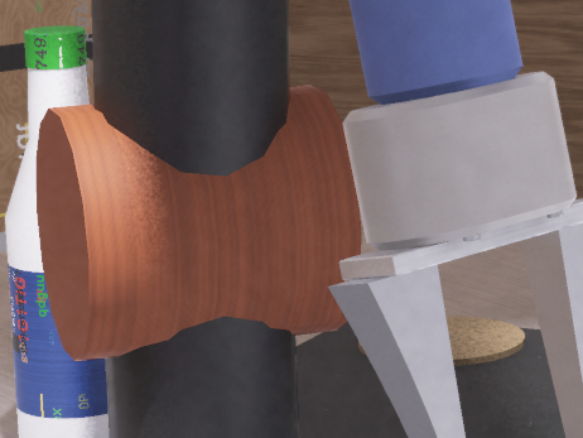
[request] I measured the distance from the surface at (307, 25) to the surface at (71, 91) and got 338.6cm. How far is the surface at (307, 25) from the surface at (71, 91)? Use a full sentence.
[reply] Taking depth into account, the surface at (307, 25) and the surface at (71, 91) are 338.6cm apart.
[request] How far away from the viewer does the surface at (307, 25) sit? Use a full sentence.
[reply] Relative to the camera, the surface at (307, 25) sits at a depth of 468.7cm.
